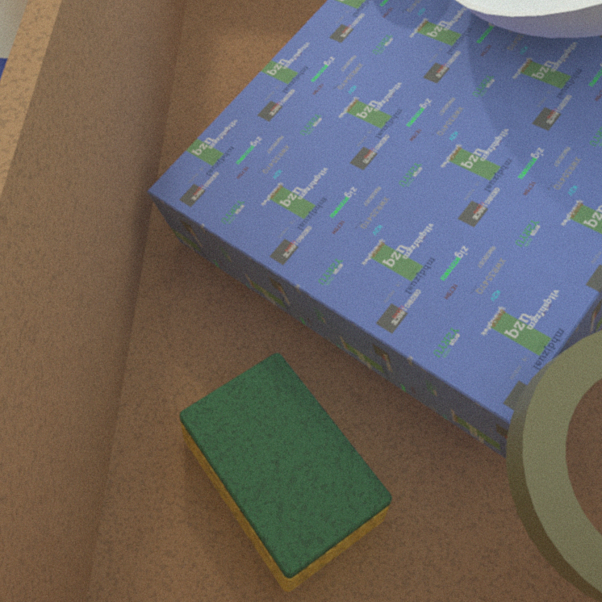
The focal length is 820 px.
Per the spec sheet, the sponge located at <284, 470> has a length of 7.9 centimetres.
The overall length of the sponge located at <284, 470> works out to 7.9 centimetres.
